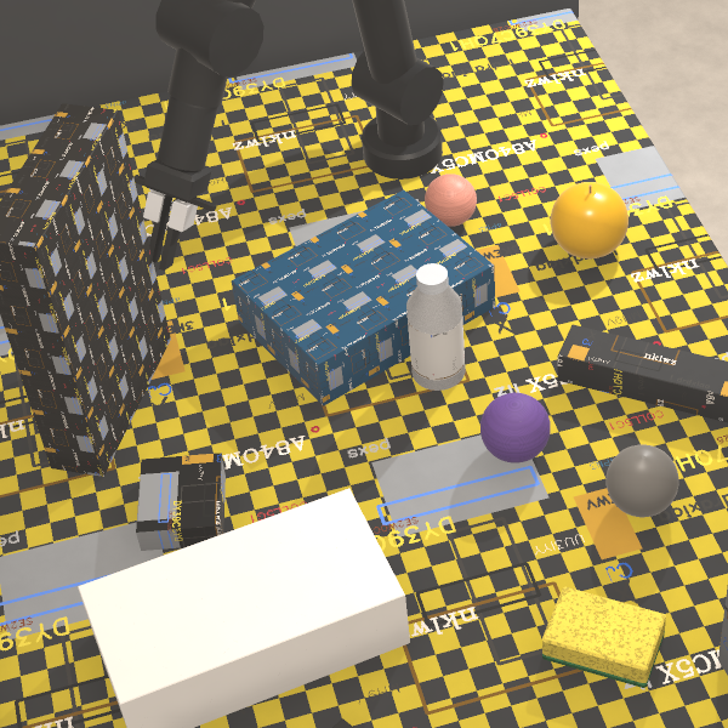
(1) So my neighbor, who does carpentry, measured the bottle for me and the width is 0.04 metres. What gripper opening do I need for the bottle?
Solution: Width-wise, the bottle comes in at 0.04 metres.
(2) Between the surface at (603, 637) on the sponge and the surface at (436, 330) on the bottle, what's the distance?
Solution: As the crow flies, the surface at (603, 637) on the sponge to the surface at (436, 330) on the bottle is 0.27 metres.
